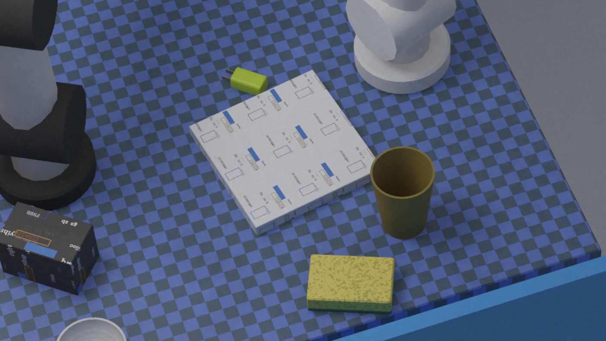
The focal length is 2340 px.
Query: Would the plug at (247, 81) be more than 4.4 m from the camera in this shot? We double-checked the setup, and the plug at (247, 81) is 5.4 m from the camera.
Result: Yep.
